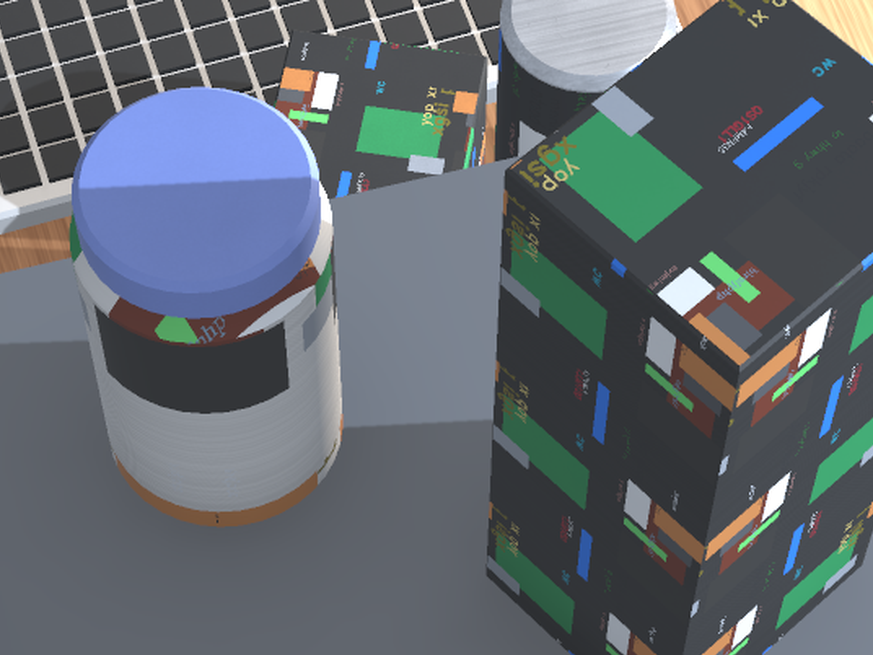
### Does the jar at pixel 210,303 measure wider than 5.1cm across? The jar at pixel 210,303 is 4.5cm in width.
No.

